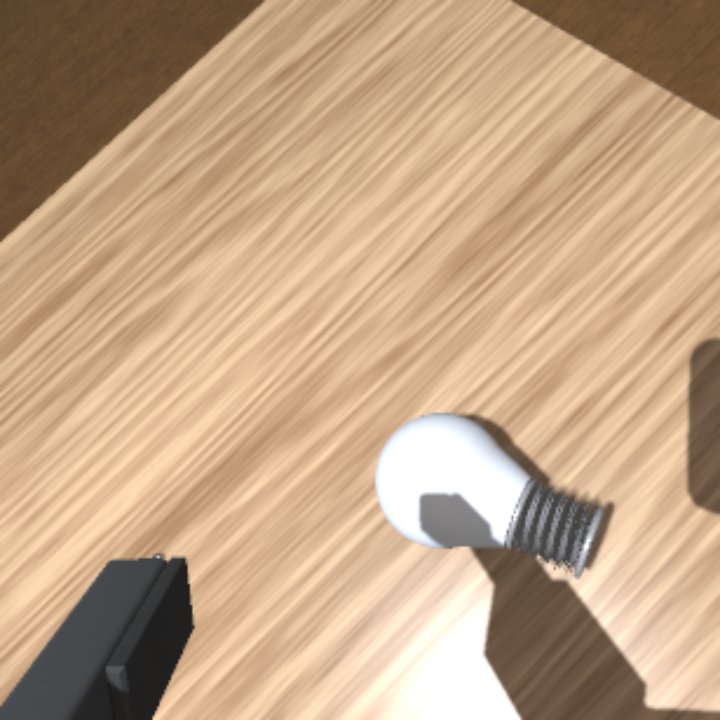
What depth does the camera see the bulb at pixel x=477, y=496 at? 227mm
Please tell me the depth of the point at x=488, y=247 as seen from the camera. 302mm
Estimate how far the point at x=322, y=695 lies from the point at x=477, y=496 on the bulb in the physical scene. 102mm
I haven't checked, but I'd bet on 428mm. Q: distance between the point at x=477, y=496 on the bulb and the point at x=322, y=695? 102mm
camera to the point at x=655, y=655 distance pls 232mm
